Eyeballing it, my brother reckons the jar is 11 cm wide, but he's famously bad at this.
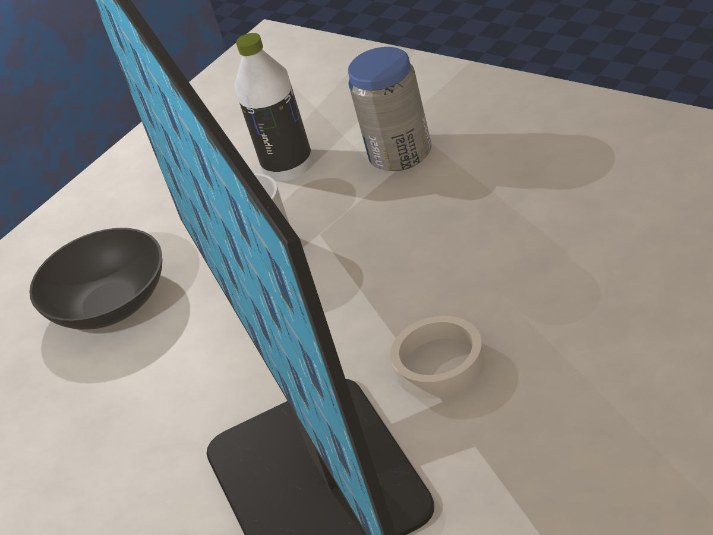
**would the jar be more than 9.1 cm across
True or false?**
false

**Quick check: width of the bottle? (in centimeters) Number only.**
6.5

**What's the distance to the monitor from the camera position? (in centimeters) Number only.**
97.6

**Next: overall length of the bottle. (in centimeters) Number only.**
19.4

